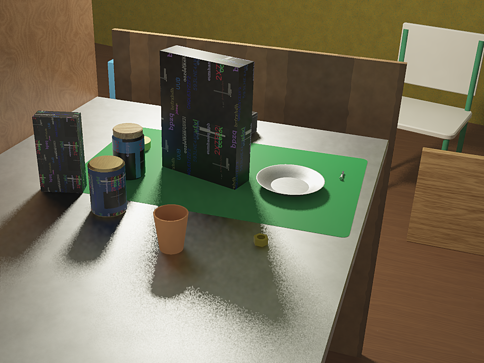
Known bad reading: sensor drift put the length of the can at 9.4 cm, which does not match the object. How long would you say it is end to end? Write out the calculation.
Depth ≈ 128.2 cm
Edges: (105, 155), (108, 216)
Apparent span = √((108 - 105)² + (216 - 155)²) = 61 px
Focal length ≈ 630 px
Physical span = depth × apparent span / focal length = 128.2 × 61 / 630 = 12.4 cm
